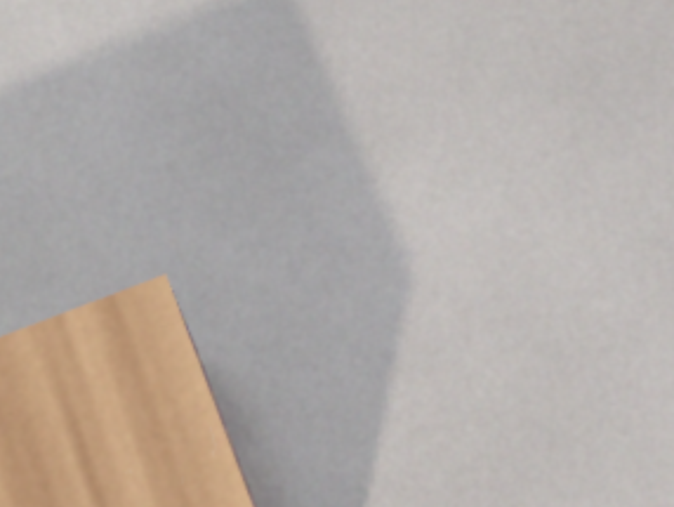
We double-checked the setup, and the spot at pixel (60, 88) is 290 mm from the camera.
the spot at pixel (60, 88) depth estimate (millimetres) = 290
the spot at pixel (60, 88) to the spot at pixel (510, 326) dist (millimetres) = 122
